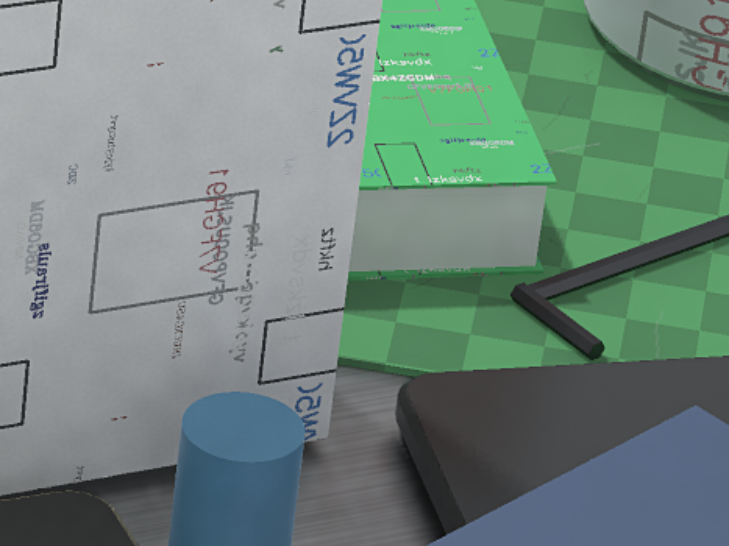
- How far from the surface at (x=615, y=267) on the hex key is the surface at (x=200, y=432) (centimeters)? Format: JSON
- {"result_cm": 15.8}
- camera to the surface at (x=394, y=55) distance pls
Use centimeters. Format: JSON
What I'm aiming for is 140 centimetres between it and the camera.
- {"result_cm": 131.2}
